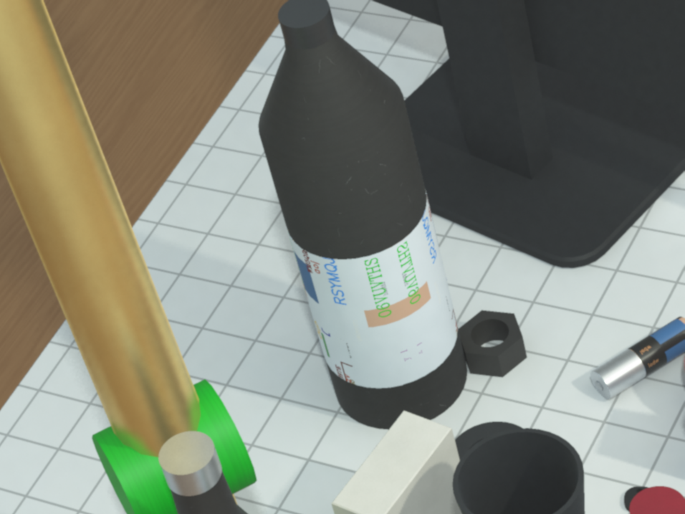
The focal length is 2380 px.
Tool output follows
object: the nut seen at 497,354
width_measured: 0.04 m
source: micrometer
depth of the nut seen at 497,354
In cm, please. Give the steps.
Real size: about 4.0 cm (from the question)
Opposite edges: (464, 350), (522, 336)
Size in the image = sqrt((522 - 464)^2 + (350 - 336)^2) = 60 px
Distance = focal length * real size / size in the image = 2380 * 4.0 / 60 = 158.7 cm
